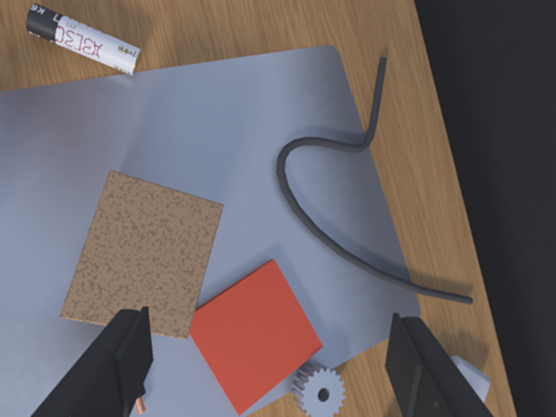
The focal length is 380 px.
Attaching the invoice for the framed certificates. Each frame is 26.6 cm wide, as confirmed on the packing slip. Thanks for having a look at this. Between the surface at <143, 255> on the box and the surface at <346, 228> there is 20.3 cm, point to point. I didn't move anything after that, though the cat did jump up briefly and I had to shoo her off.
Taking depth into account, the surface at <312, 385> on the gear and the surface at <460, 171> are 55 cm apart.
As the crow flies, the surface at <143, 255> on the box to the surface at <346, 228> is 20.3 cm.
